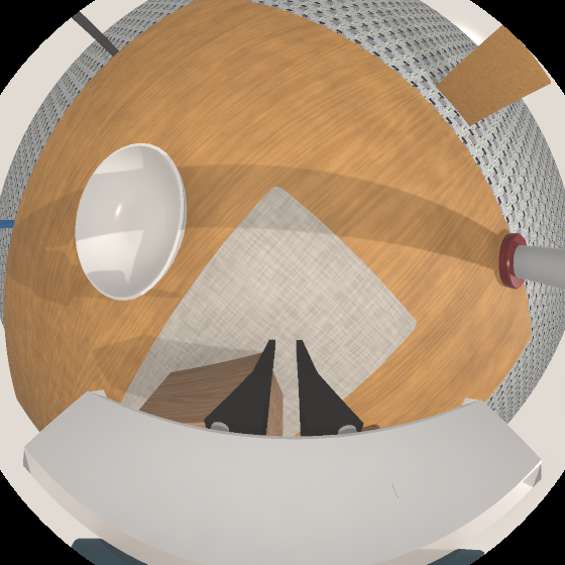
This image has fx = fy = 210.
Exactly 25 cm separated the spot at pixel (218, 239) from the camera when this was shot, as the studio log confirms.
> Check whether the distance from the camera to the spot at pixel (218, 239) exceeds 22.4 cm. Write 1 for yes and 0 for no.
1
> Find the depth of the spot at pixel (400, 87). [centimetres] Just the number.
20.3
